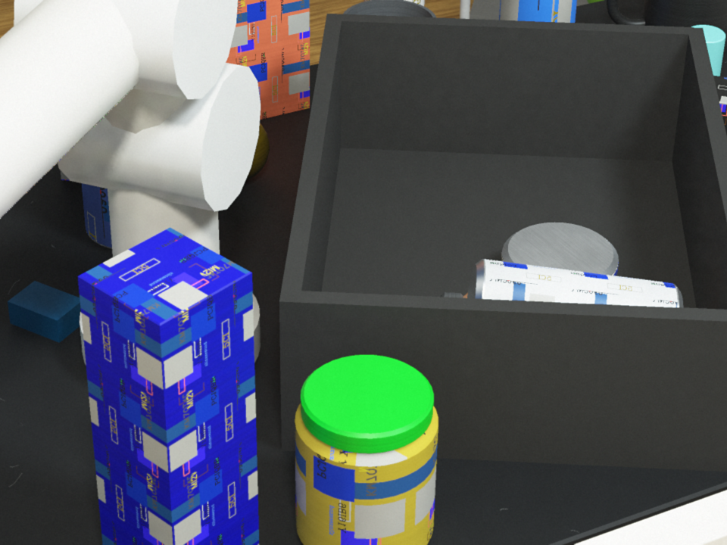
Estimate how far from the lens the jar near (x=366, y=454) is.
The jar near (x=366, y=454) sits about 102.8 centimetres away.
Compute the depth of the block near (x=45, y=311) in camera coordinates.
126.5 centimetres, roughly.
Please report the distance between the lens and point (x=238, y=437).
Roughly 101.5 centimetres from the viewpoint.
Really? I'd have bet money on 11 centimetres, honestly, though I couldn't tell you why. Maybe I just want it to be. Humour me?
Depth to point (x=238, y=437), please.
About 101.5 centimetres.
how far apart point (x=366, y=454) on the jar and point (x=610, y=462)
21 centimetres
